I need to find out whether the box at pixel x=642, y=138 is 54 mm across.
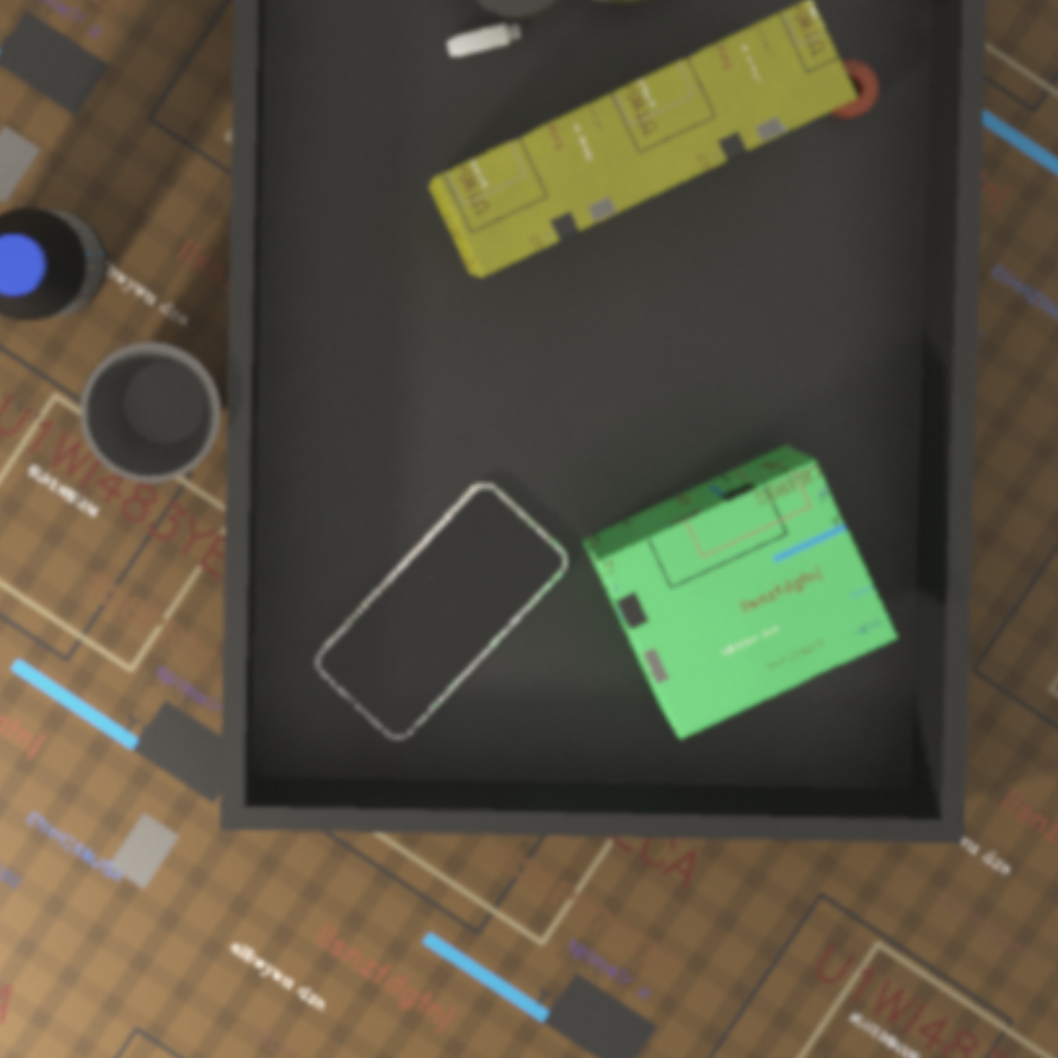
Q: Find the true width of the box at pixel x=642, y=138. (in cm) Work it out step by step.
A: Distance ≈ 113.9 cm
Edges: (618, 89), (665, 187)
Span in pixels = √((665 - 618)² + (187 - 89)²) = 109 px
Focal length ≈ 2310 px
Physical span = distance × span in pixels / focal length = 113.9 × 109 / 2310 = 5.4 cm
